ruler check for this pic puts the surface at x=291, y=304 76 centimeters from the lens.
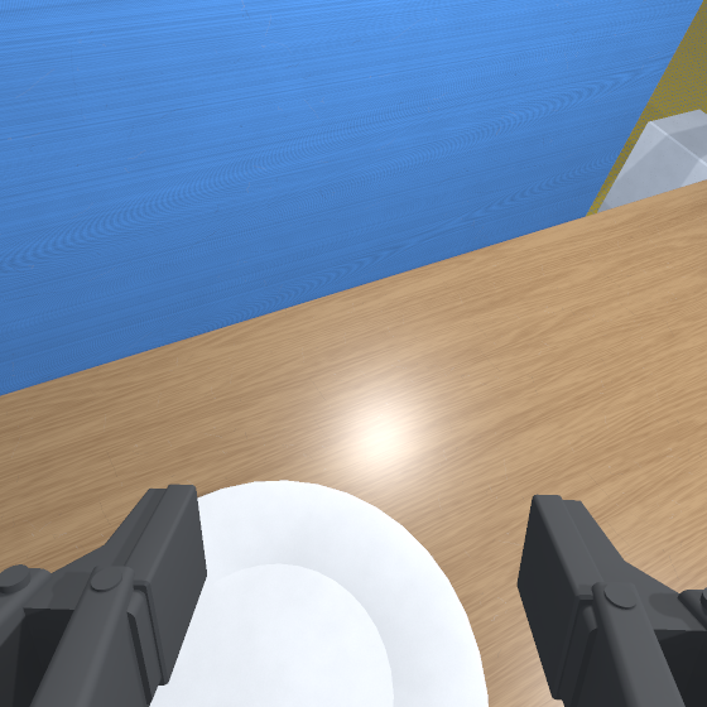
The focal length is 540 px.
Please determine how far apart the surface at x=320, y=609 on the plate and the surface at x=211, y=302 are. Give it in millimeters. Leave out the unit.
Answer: 463
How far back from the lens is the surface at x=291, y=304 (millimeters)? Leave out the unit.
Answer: 760
